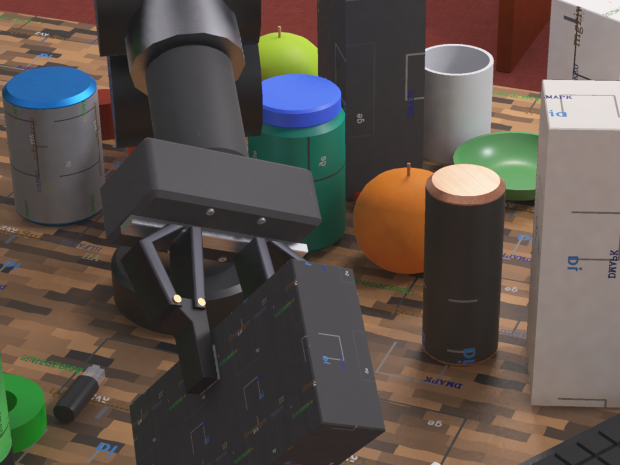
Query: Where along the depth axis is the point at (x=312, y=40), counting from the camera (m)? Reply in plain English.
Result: The distance from the camera to the point at (x=312, y=40) is 3.432 m.
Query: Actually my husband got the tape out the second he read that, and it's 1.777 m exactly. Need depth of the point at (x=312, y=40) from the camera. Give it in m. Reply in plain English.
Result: The point at (x=312, y=40) has a depth from the camera of 1.777 m.
